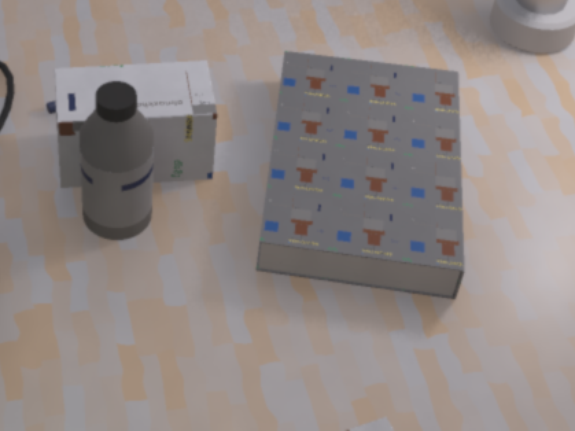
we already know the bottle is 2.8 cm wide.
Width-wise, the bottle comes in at 2.8 cm.
